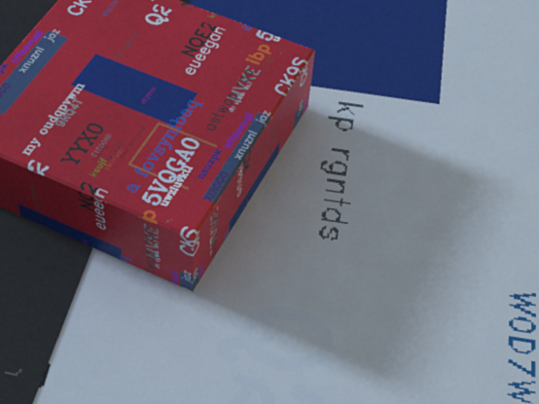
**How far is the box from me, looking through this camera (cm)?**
33.8 cm or so.

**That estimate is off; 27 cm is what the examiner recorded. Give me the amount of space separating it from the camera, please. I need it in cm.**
That's 27 cm.

